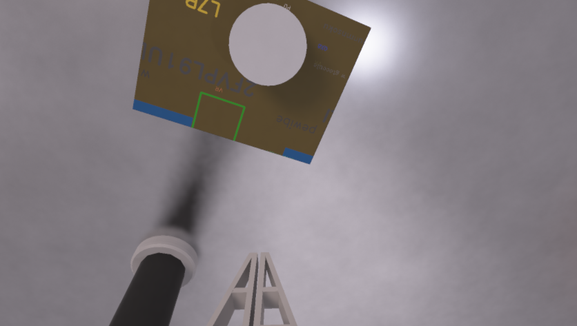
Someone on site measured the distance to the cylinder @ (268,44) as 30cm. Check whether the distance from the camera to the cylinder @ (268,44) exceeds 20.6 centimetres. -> yes
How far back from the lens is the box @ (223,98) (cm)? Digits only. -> 37.5
